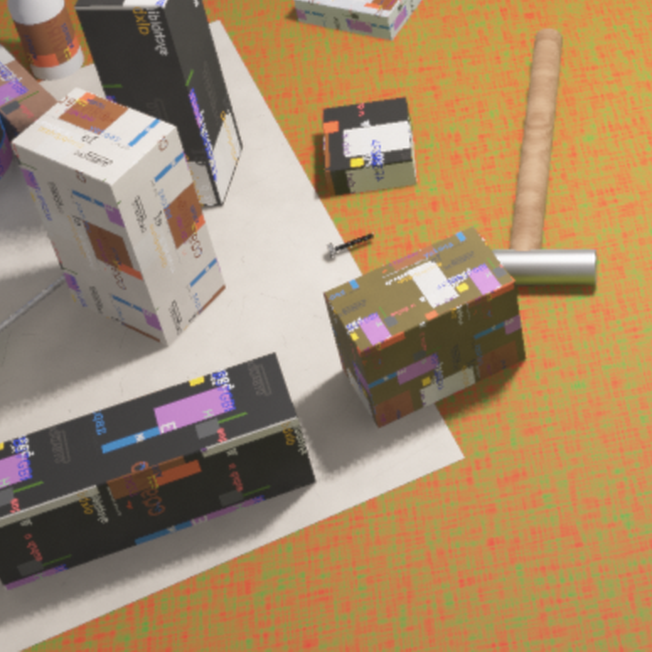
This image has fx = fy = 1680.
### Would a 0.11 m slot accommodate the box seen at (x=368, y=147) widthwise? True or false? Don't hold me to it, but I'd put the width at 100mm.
true

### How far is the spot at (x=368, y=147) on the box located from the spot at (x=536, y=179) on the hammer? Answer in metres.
roughly 0.14 m

